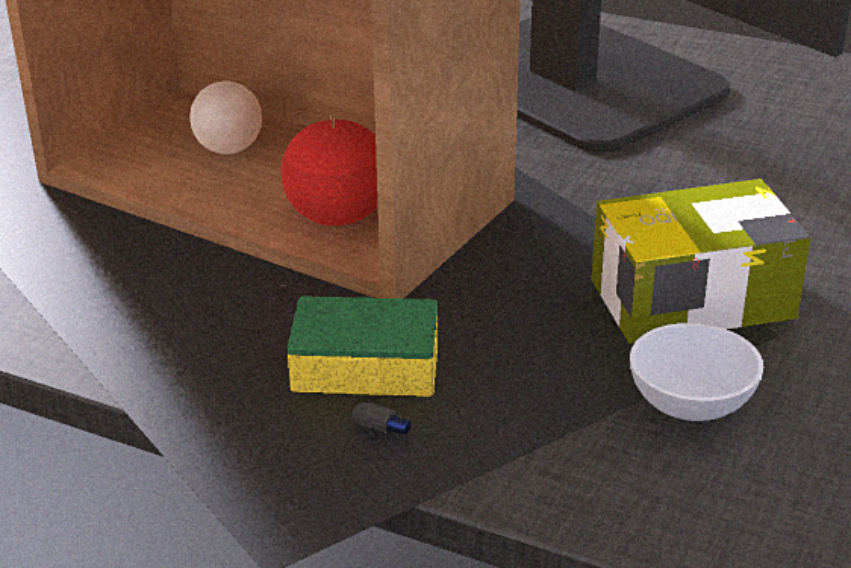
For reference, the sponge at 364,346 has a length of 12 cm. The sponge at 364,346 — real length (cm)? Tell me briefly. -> It's 12 cm, as stated.
